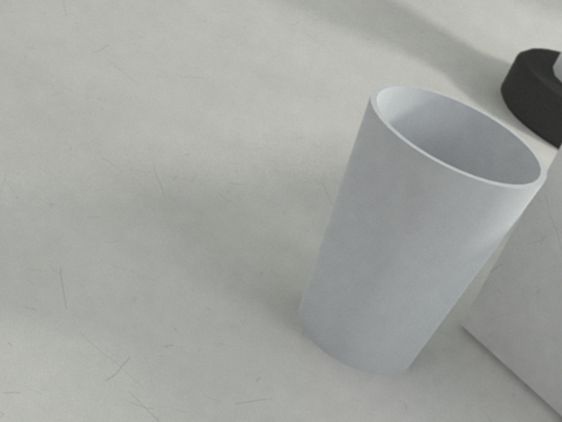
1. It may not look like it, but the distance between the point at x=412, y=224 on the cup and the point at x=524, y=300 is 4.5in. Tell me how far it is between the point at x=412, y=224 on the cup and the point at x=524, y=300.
The distance from the point at x=412, y=224 on the cup to the point at x=524, y=300 is 4.5in.
